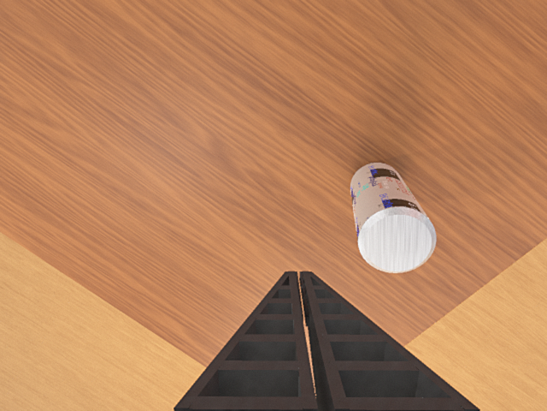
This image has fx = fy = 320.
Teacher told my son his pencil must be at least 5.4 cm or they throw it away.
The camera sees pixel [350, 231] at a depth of 37 cm.
